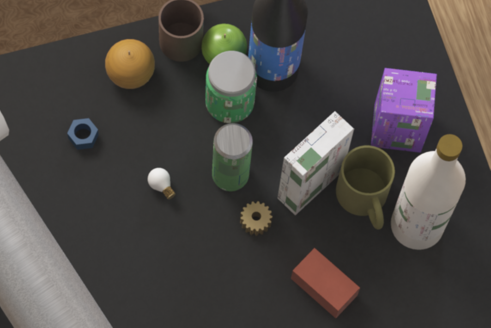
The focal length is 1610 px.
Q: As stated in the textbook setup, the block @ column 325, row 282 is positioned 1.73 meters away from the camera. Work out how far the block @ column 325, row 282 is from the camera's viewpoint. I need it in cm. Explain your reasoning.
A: Distance from the camera = 173.0 cm (from the question)
Answer: 173.0 cm
